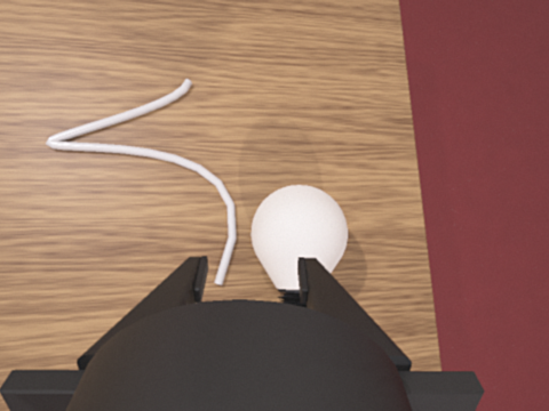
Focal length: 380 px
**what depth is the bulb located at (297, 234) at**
20.5 cm.

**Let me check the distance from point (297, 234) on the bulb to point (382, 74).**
17.2 cm.

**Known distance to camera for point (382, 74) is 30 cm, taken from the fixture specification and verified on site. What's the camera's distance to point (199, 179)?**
25.6 cm.

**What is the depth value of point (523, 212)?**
137.4 cm.

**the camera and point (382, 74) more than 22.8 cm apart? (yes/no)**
Yes.

